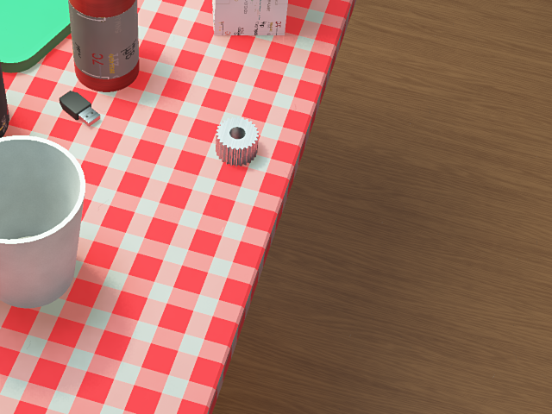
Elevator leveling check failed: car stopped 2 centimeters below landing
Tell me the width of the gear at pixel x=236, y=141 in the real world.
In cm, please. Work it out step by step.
Depth ≈ 88.8 cm
Opposite edges: (216, 141), (257, 141)
Span in the image = 257 - 216 = 41 px
Focal length ≈ 1210 px
Real span = depth * span in the image / focal length = 88.8 * 41 / 1210 = 3.0 cm
